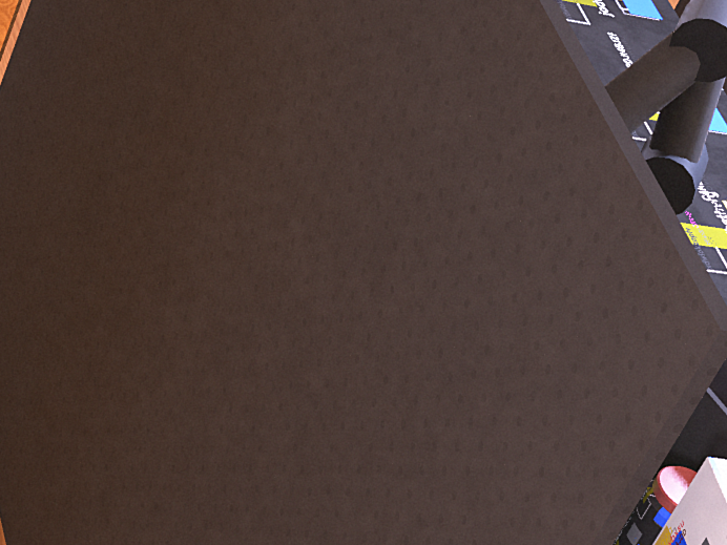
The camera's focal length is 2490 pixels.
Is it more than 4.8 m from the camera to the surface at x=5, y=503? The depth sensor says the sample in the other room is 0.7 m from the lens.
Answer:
No
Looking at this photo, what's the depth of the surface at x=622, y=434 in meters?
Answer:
2.1 m
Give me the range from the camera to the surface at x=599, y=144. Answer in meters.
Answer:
2.2 m
